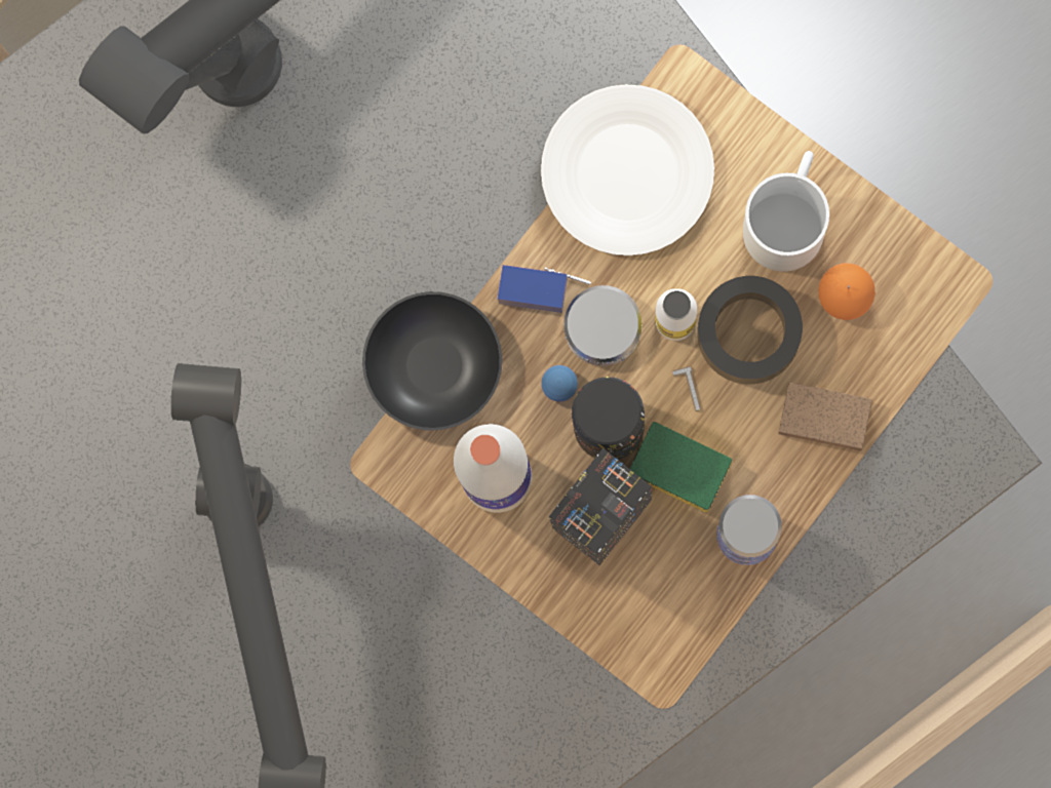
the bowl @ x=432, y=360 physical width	0.15m
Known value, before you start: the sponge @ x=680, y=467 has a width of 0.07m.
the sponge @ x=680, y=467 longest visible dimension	0.1m
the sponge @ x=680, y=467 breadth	0.07m
